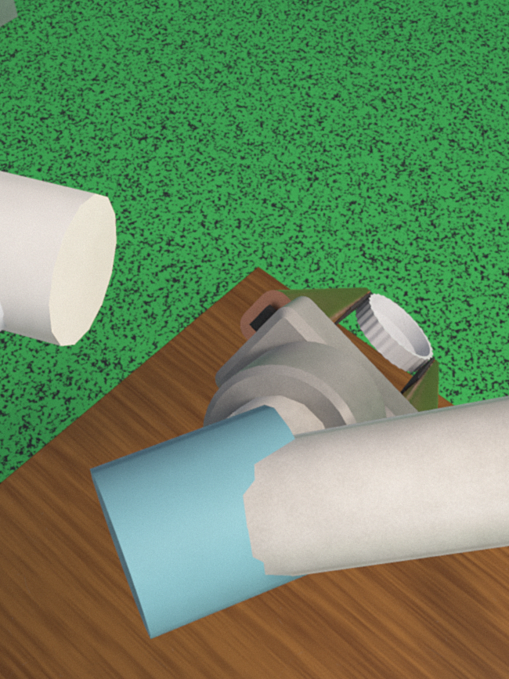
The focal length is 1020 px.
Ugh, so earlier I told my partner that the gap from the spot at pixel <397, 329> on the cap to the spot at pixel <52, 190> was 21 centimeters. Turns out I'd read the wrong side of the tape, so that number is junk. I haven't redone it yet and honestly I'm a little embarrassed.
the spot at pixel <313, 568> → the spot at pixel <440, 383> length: 174.1 centimeters.
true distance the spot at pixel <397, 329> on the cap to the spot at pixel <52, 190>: 24.2 centimeters.
